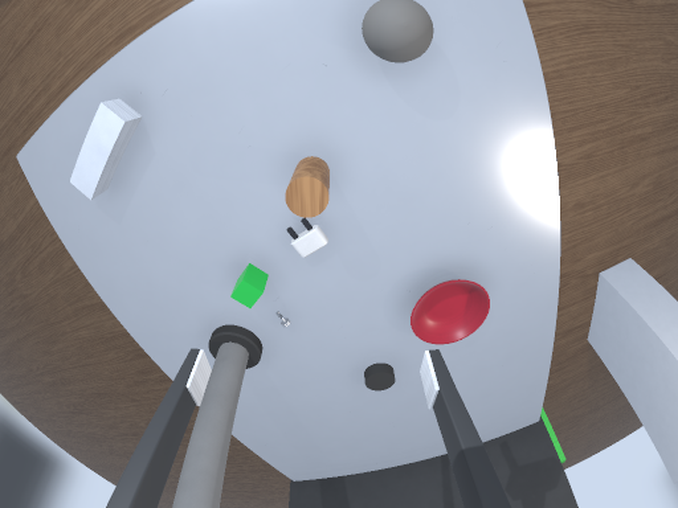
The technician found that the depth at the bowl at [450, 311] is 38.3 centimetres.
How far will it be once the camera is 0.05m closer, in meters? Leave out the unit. 0.333
